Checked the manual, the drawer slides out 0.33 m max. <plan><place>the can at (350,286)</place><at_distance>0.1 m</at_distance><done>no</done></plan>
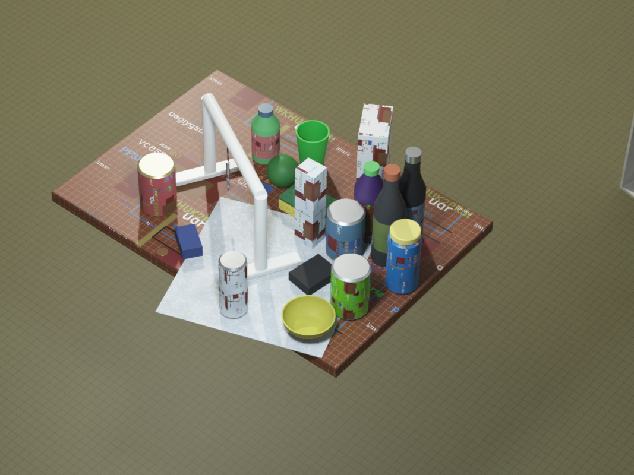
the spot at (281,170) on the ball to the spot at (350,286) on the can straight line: 0.38 m.
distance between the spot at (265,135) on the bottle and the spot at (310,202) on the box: 0.26 m.
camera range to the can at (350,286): 3.26 m.
